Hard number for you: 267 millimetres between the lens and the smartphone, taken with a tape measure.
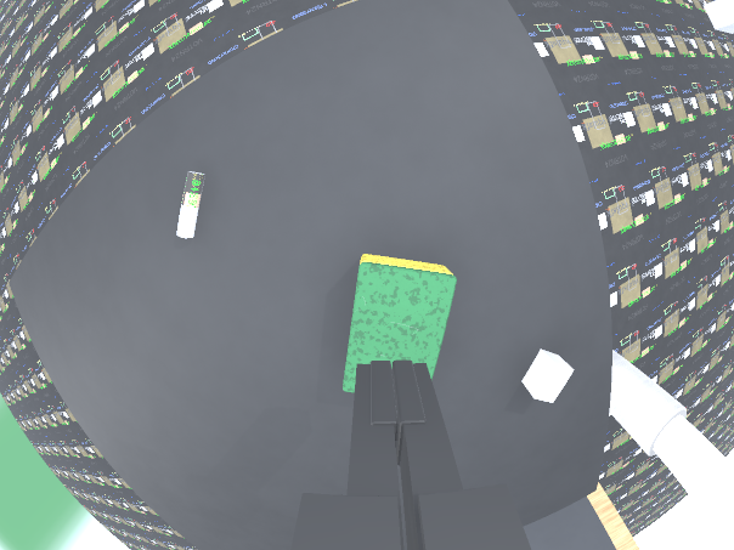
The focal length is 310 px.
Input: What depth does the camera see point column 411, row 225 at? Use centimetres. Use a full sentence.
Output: Point column 411, row 225 is at a depth of 21 centimetres.
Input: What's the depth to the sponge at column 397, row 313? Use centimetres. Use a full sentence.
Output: The camera is separated from the sponge at column 397, row 313 by 19 centimetres.
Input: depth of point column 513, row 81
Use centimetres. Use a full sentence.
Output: Measured from the camera, point column 513, row 81 is 18 centimetres away.
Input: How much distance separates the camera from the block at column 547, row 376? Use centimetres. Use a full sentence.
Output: The camera sees the block at column 547, row 376 at a depth of 20.8 centimetres.
